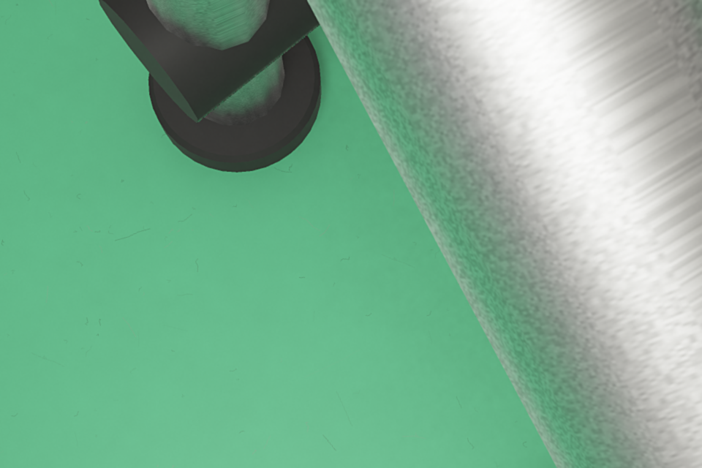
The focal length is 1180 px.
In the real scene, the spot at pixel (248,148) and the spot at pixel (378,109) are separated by 59.5 cm, point to point.
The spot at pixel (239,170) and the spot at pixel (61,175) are 12.7 cm apart.
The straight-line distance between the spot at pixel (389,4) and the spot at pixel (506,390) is 63.6 cm.
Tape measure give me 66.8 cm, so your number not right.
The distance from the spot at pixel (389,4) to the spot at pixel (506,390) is 66.8 cm.
